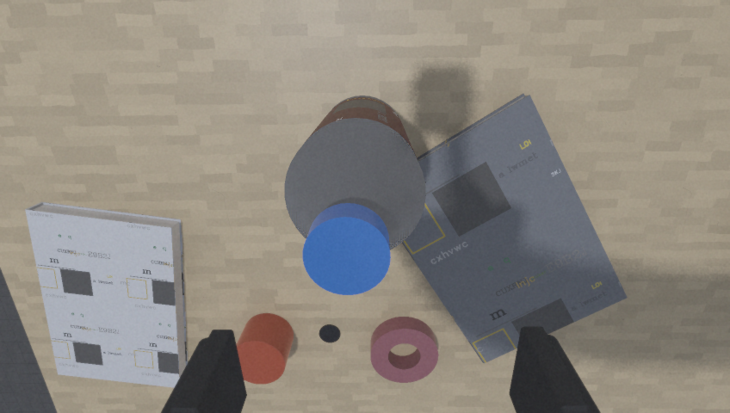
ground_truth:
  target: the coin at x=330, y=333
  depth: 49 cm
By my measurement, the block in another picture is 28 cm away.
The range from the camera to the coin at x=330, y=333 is 49 cm.
